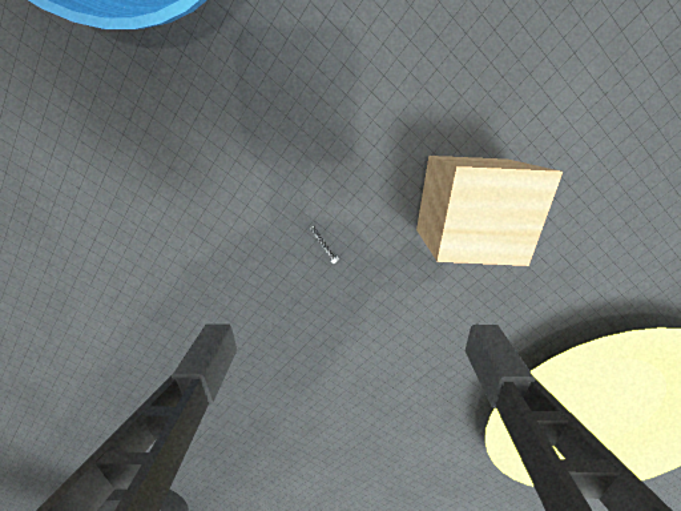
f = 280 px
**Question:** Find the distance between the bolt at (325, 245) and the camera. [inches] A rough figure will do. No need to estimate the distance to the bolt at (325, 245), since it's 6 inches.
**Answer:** 6

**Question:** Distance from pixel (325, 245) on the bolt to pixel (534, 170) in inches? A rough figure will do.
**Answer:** 4

